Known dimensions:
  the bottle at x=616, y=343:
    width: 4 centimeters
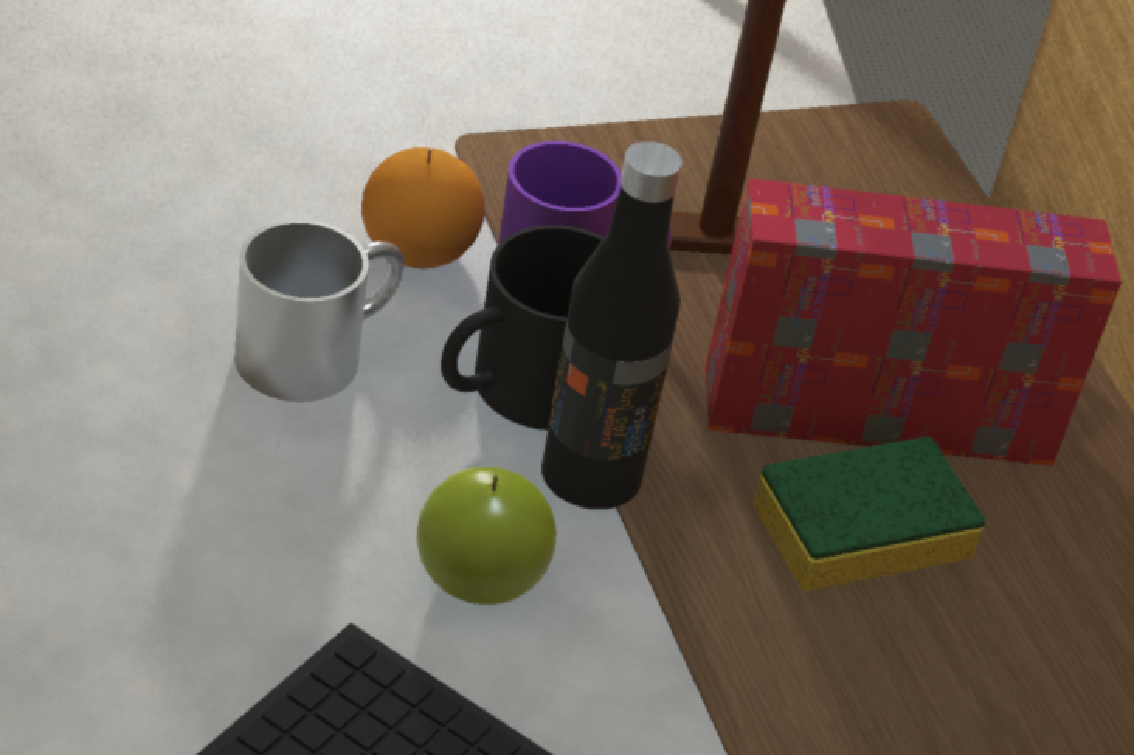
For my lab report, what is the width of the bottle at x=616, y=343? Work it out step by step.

Real size ≈ 4.0 cm (from the question)
So the width is 4.0 cm.
